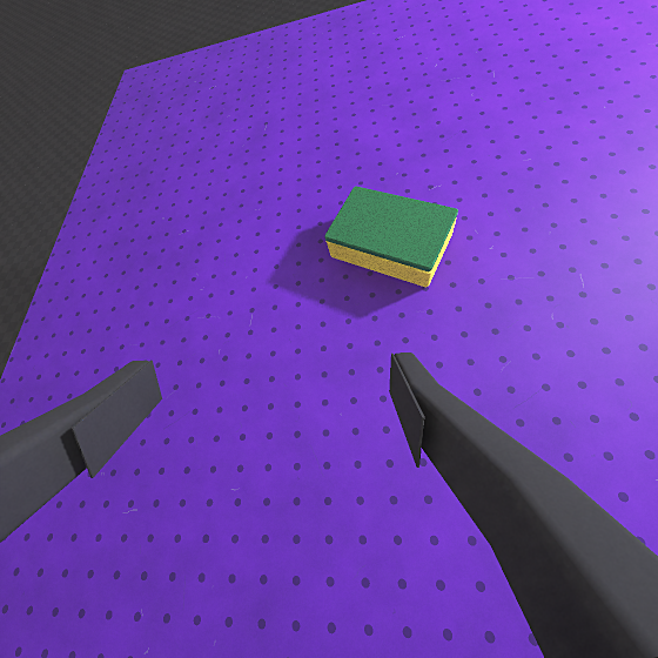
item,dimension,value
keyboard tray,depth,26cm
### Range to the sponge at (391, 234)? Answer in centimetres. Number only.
25.5

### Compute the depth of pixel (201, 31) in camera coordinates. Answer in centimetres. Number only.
202.5

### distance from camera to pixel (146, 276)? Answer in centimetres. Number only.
33.6

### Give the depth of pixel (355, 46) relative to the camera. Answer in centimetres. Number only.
42.8

